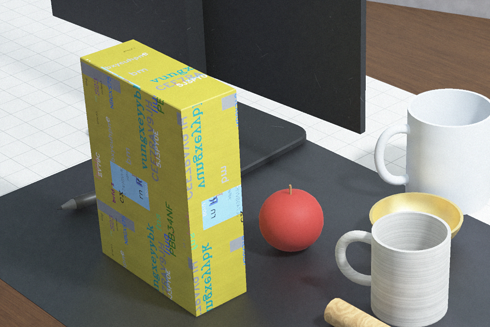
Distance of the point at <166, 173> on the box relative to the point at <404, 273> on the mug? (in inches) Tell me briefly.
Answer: 9.1 inches
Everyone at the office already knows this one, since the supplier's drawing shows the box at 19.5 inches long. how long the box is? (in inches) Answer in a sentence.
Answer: It's 19.5 inches long.
